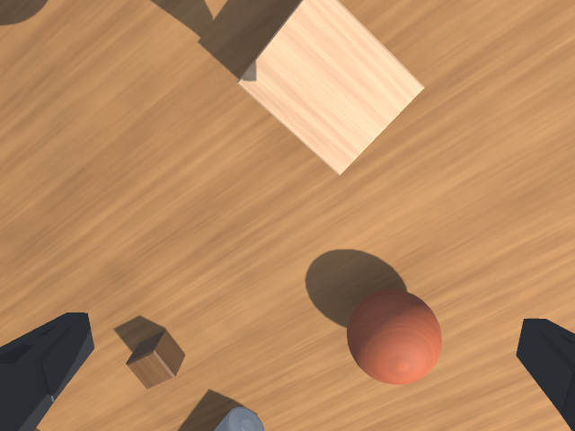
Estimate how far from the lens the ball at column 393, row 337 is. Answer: Approximately 224 mm.
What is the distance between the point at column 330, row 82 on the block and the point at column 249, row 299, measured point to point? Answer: Approximately 158 mm.
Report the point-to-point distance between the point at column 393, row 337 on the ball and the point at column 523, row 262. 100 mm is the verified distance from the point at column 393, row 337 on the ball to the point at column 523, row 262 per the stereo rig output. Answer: 100 mm.
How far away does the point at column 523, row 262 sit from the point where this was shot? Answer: Approximately 246 mm.
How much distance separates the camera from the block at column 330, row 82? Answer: Approximately 184 mm.
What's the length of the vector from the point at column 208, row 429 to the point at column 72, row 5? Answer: Approximately 297 mm.
